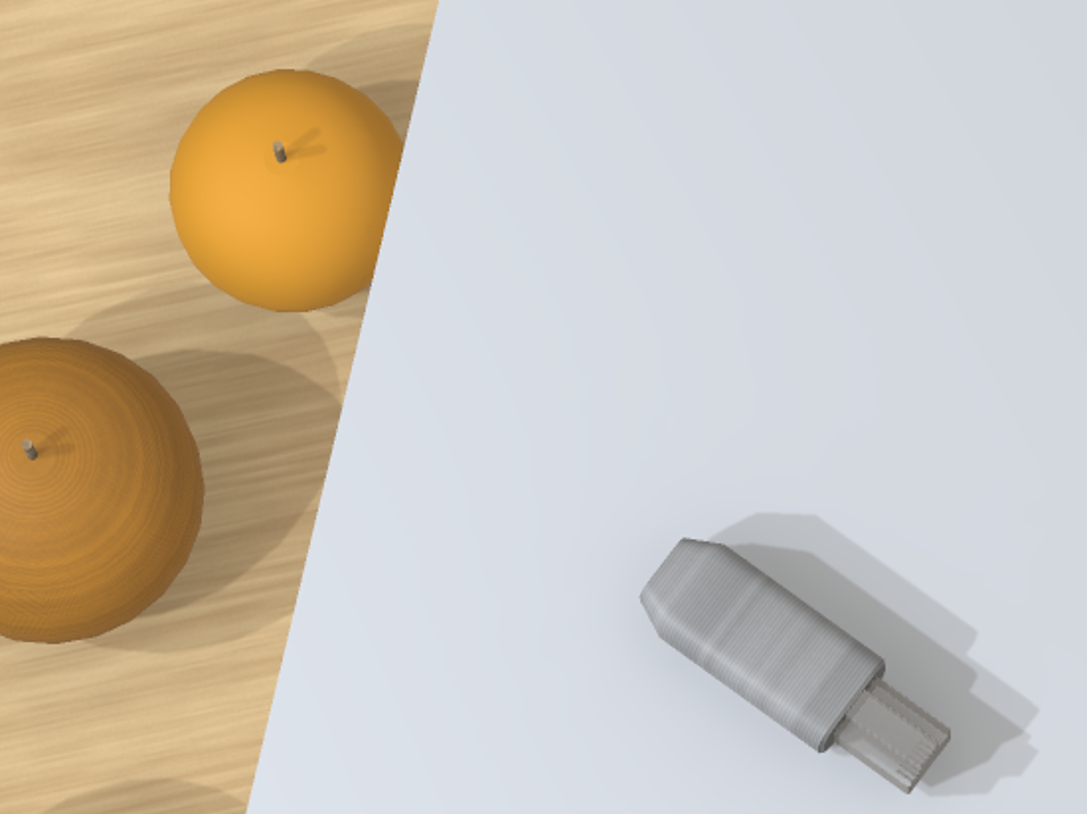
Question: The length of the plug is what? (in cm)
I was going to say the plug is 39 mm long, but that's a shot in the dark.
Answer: Approximately 5.4 cm

